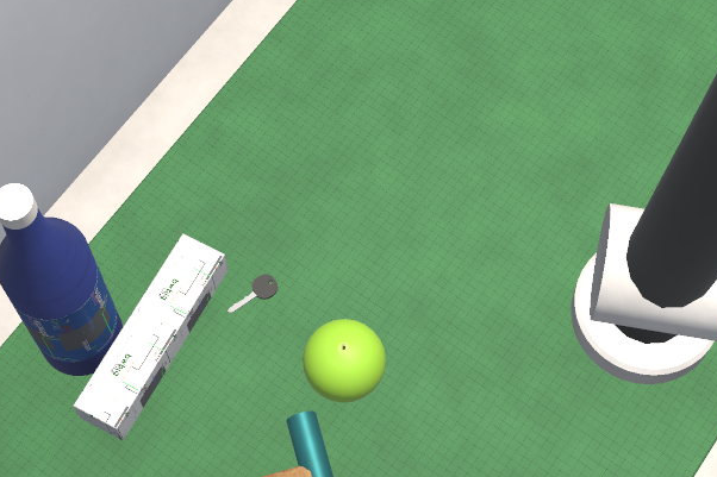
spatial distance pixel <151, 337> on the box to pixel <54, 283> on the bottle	7 inches.
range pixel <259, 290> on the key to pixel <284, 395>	4 inches.
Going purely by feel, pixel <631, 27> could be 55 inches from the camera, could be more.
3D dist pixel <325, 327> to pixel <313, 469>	5 inches.
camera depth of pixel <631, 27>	60 inches.
